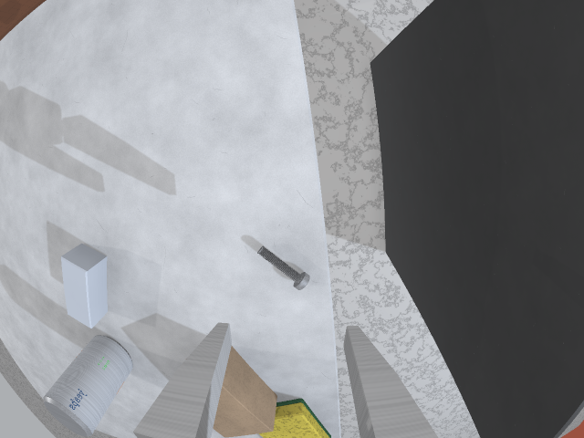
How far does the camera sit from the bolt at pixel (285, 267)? The camera is 221 mm from the bolt at pixel (285, 267).
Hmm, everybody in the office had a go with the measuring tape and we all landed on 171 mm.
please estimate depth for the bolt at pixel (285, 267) The camera is 171 mm from the bolt at pixel (285, 267).
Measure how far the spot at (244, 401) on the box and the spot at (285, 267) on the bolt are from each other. 110 mm
